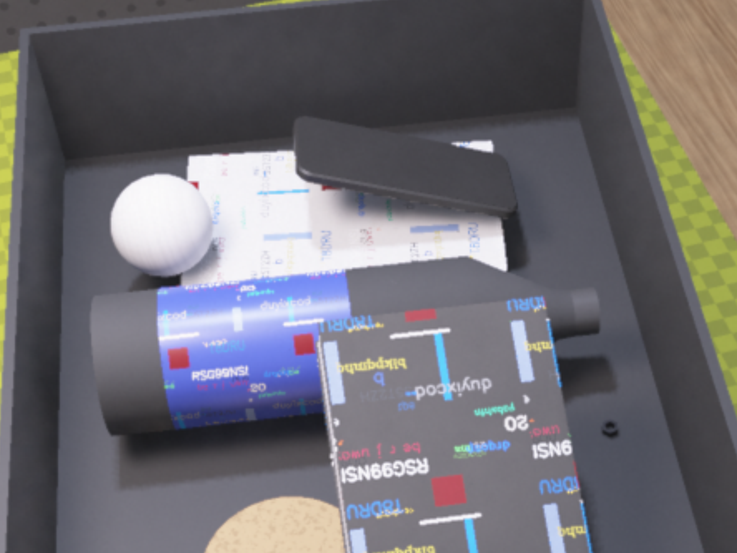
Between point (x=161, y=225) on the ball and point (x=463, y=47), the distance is 27.3 cm.
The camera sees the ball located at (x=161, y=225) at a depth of 98.3 cm.
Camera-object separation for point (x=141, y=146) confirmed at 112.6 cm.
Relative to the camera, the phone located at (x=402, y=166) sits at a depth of 101.3 cm.
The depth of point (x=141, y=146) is 112.6 cm.
